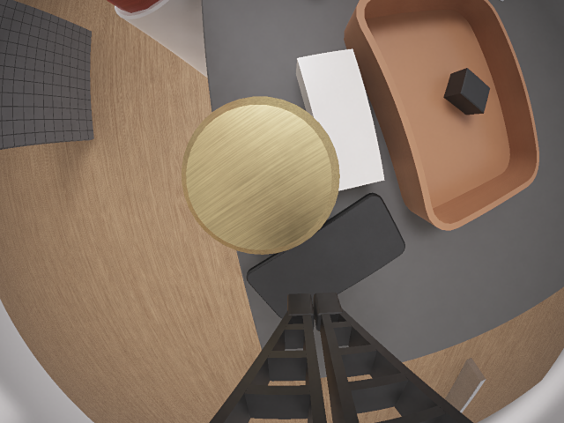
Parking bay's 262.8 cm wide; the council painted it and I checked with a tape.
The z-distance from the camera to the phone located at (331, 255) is 22.3 cm.
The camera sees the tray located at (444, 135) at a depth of 19.2 cm.
